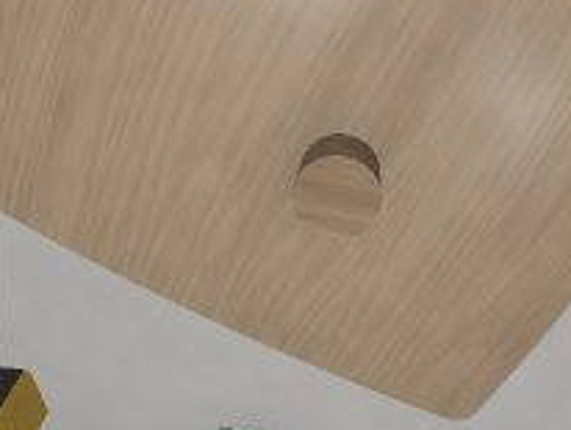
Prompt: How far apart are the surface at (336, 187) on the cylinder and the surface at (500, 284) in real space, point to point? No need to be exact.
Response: 10 cm

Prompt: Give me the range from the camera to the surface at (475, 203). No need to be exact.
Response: 22 cm

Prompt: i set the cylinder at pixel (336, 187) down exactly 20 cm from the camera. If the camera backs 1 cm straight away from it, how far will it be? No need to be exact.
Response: 21 cm

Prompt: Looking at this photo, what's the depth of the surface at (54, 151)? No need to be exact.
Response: 24 cm

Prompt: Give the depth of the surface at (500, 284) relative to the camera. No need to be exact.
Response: 24 cm

